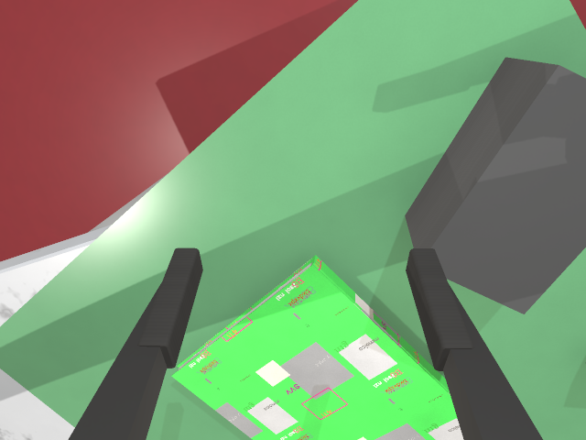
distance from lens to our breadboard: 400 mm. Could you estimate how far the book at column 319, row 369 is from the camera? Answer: 272 mm.
